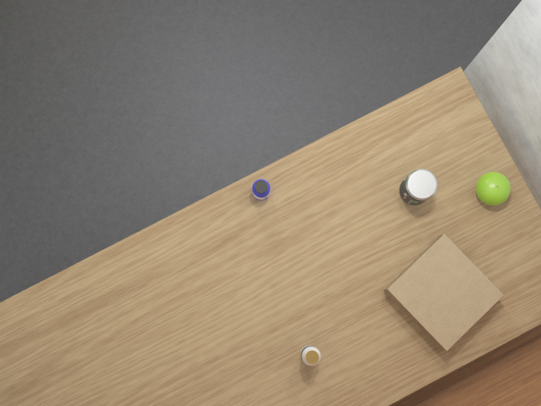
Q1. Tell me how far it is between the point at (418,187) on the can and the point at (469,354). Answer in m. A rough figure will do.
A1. 0.4 metres.

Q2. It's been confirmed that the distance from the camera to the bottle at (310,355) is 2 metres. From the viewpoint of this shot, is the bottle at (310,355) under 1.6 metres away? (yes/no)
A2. No.

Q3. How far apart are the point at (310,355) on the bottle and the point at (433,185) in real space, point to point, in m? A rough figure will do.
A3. 0.5 metres.

